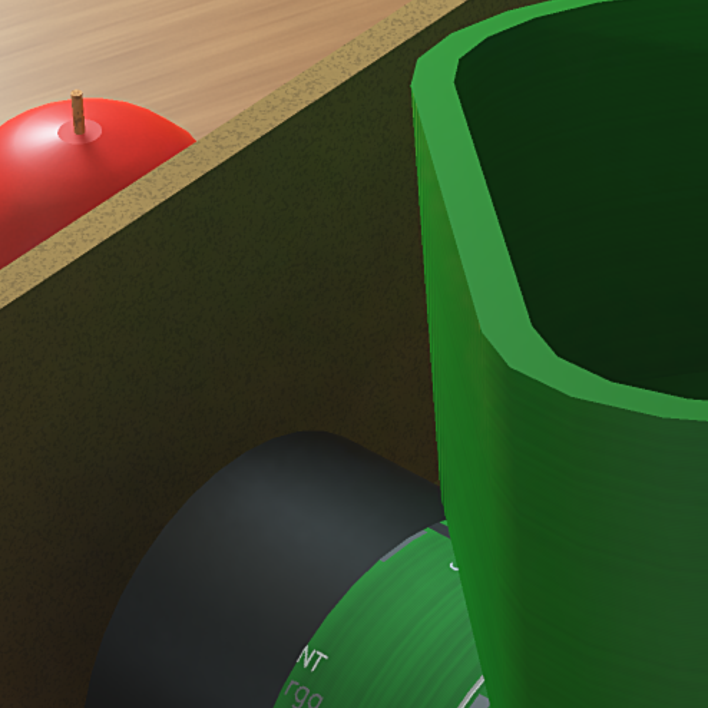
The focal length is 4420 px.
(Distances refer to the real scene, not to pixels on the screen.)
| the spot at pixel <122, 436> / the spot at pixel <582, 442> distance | 23.1 centimetres |
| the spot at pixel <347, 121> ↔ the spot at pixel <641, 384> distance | 7.9 centimetres |
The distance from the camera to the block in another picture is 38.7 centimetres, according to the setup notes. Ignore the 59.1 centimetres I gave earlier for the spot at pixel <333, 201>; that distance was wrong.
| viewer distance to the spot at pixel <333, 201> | 88.6 centimetres |
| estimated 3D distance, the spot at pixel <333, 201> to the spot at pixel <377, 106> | 2.1 centimetres |
